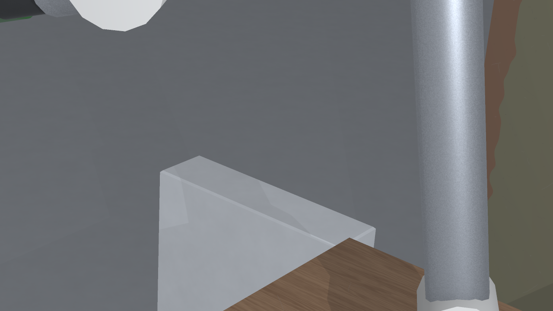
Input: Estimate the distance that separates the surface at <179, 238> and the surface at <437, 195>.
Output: 1269 mm
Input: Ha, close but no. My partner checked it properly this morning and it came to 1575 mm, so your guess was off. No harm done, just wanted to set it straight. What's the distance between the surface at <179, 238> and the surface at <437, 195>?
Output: 1575 mm
